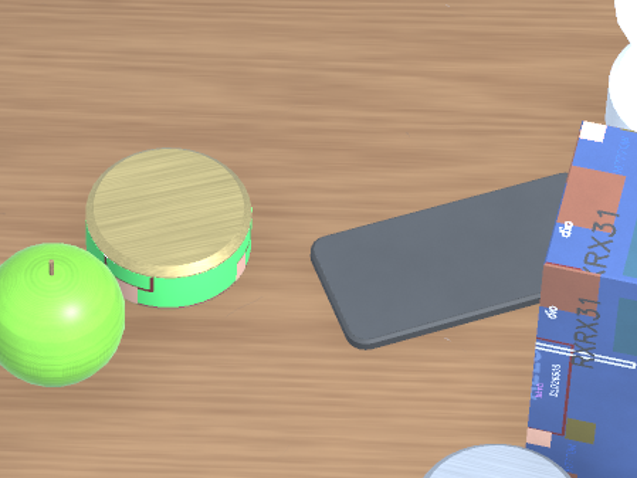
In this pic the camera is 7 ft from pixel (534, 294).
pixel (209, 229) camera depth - 7 ft
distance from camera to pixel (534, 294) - 7 ft
